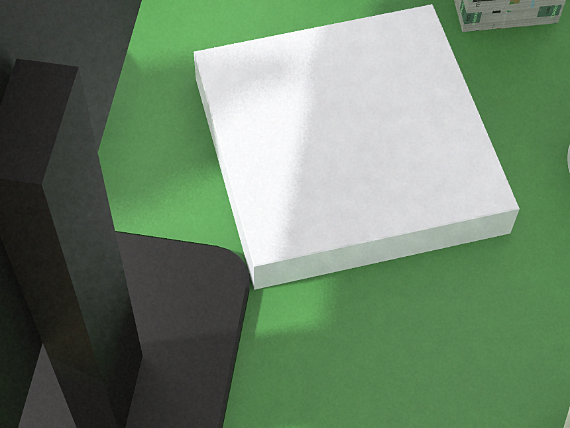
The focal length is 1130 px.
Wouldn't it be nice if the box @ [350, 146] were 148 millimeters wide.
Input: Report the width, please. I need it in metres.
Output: Something like 0.17 metres.
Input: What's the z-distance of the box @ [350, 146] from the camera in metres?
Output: Around 0.718 metres.
